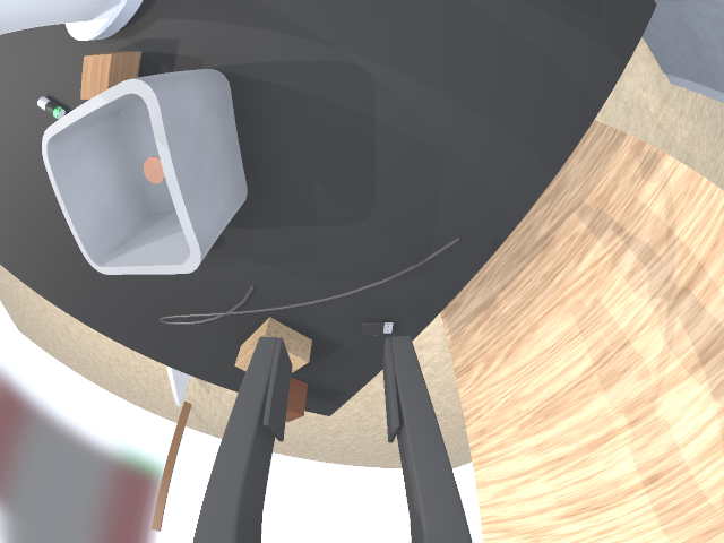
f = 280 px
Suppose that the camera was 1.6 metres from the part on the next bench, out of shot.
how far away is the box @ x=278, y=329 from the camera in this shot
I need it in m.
0.28 metres
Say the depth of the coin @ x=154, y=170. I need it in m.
0.172 metres
